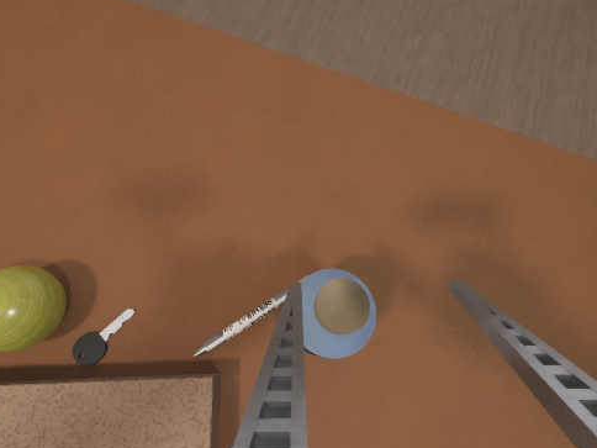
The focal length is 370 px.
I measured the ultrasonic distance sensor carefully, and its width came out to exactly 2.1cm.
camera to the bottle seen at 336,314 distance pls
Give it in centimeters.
20.4 cm
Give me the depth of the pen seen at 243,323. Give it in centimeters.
31.2 cm
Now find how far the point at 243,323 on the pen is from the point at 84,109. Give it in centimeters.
28.1 cm
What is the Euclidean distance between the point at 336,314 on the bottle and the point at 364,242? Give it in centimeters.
15.6 cm
